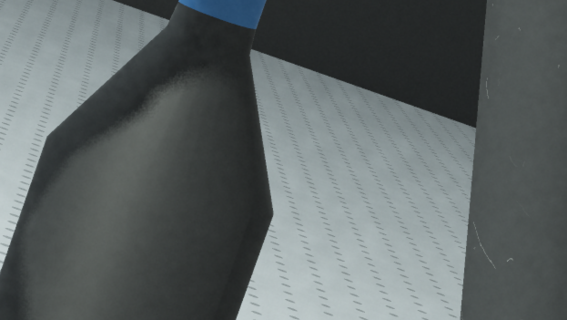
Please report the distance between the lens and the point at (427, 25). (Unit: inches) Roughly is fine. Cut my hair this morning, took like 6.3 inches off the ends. 171
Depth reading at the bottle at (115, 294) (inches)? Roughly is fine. 37
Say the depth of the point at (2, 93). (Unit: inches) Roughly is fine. 110
